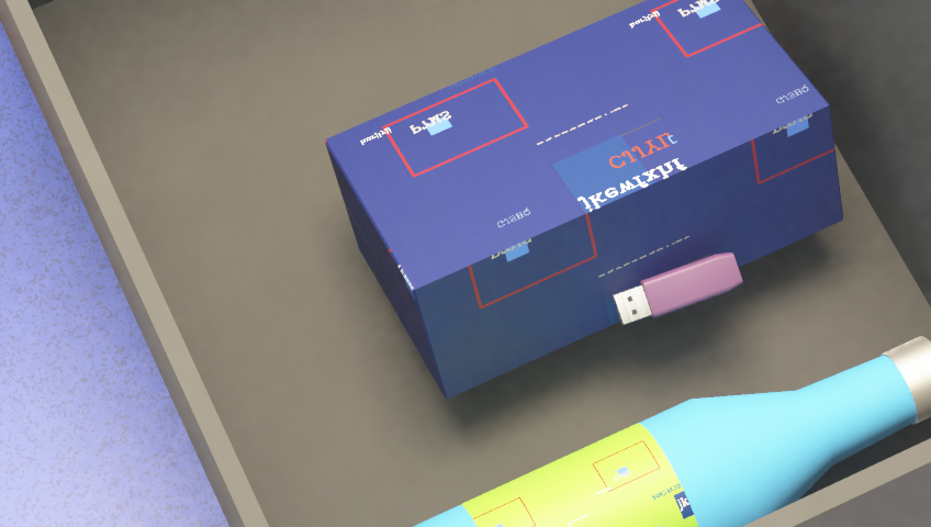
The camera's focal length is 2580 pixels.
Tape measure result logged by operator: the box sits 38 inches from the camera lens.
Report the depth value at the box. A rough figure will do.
38 inches
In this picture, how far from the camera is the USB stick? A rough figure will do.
Approximately 39 inches
